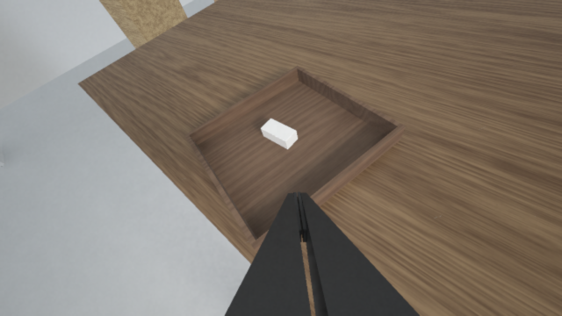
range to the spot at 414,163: 33 centimetres
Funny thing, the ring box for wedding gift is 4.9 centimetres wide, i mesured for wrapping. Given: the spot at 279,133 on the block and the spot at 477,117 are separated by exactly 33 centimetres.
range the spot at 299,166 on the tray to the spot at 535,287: 30 centimetres
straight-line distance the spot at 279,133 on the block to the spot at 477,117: 33 centimetres
